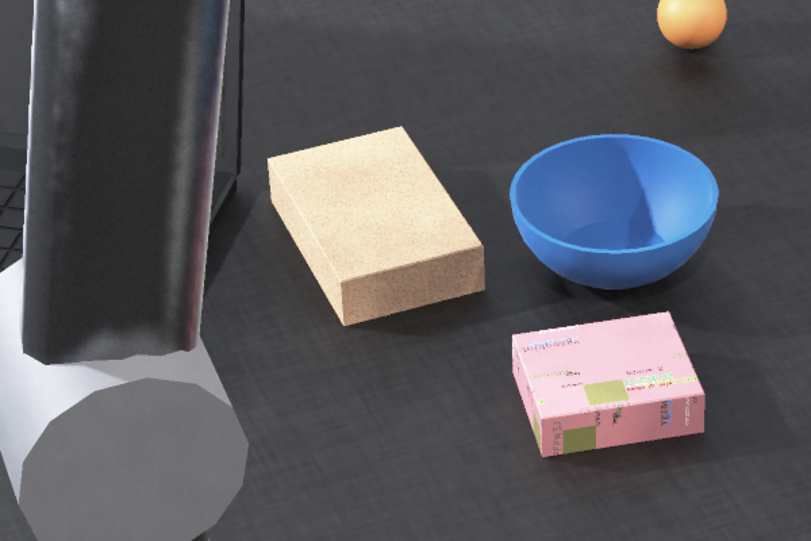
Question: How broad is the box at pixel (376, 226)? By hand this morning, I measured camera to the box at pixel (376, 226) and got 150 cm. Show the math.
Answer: Depth ≈ 150.0 cm (from the question)
Endpoints: (297, 244), (453, 204)
Size in pixels = √((453 − 297)² + (244 − 204)²) = 161 px
Focal length ≈ 2630 px
Real size = depth × size in pixels ÷ focal length = 150.0 × 161 ÷ 2630 = 9.2 cm
